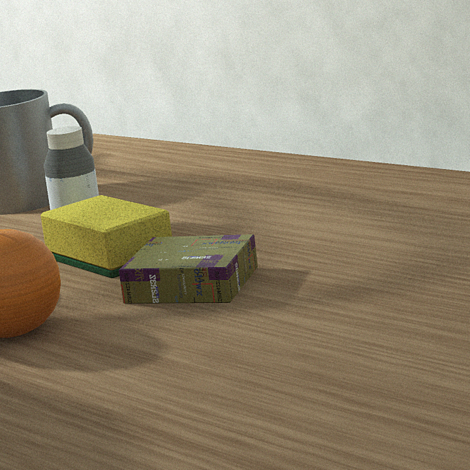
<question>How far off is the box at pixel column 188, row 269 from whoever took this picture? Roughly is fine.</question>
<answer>around 99 cm</answer>
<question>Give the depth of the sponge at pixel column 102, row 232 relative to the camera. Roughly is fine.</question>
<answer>around 107 cm</answer>
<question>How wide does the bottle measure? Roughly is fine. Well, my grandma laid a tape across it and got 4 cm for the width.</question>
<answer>4 cm</answer>
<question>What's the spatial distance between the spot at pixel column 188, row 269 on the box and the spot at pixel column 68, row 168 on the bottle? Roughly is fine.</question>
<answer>around 22 cm</answer>
